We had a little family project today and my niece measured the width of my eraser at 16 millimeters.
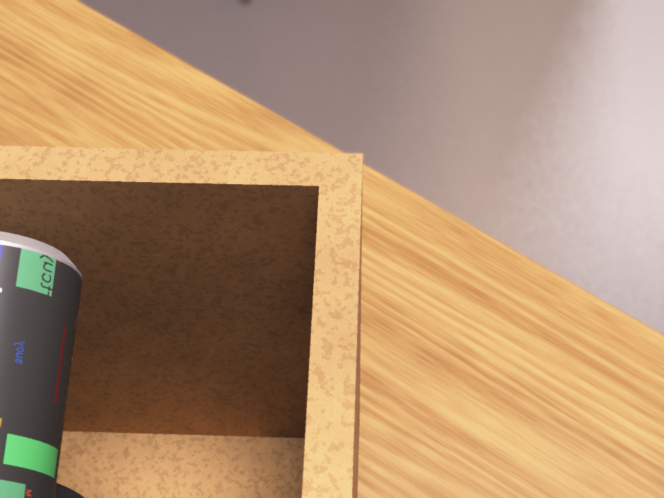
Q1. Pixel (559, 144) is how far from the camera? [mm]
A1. 1441

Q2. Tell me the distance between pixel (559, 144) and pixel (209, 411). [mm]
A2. 999

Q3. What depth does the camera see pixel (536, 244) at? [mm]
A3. 1364

